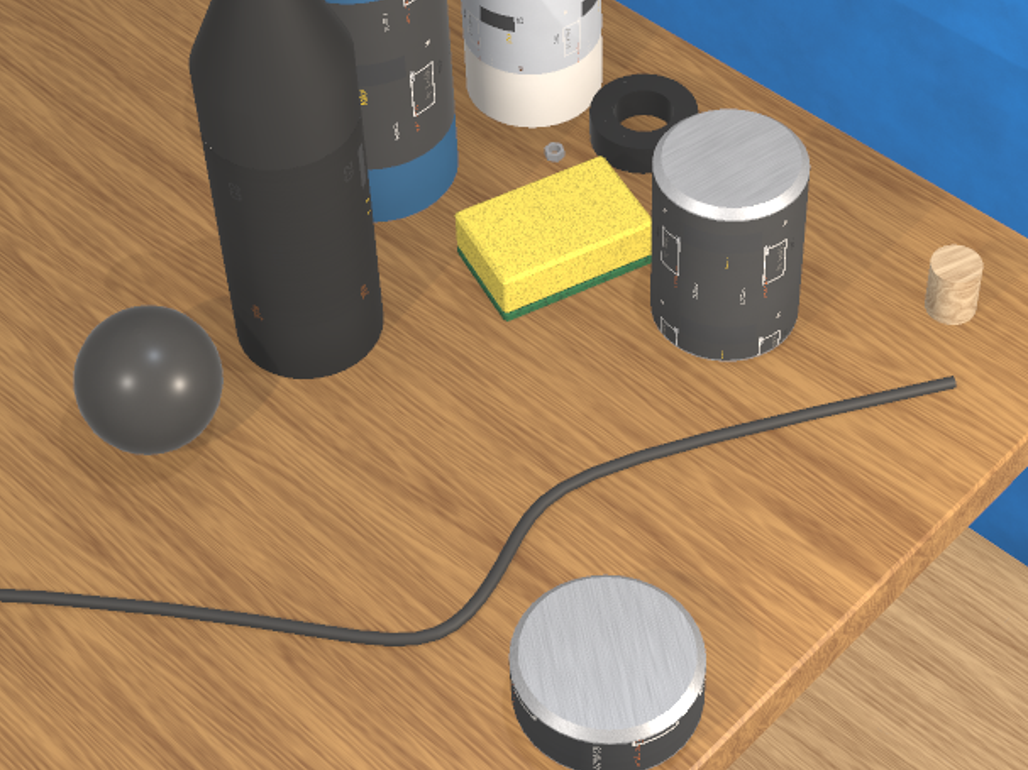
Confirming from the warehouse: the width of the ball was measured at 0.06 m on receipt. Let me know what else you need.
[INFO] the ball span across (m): 0.06
